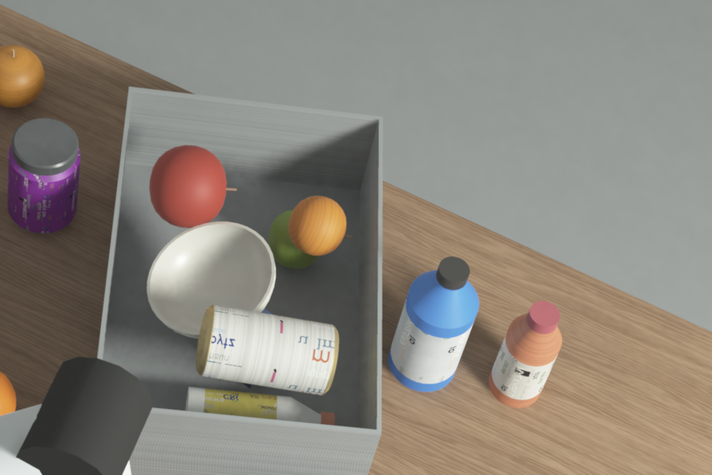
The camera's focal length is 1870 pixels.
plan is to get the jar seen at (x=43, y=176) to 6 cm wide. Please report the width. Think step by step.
Depth: about 185.3 cm
Endpoints: (8, 174), (78, 176)
Span in the image = sqrt((78 - 8)^2 + (176 - 174)^2) = 70 px
True span = depth * span in the image / focal length = 185.3 * 70 / 1870 = 6.9 cm
